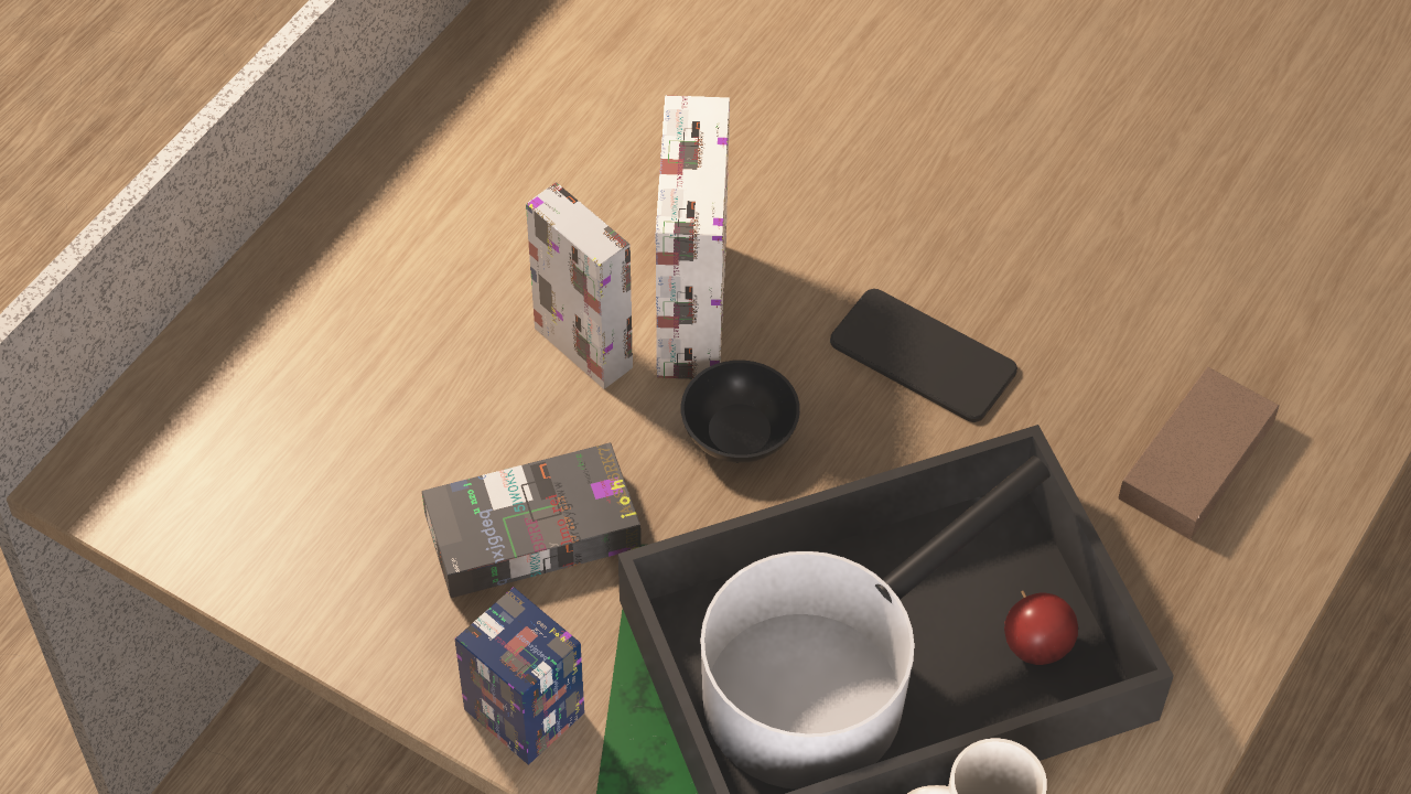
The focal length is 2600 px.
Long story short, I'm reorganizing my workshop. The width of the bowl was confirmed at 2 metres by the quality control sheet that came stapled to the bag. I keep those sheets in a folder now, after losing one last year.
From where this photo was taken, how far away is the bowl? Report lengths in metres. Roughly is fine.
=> about 2.3 metres
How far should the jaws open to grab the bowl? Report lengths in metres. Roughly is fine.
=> I think there's been a mix-up: it looks like 0.1 metres, not 2 metres.
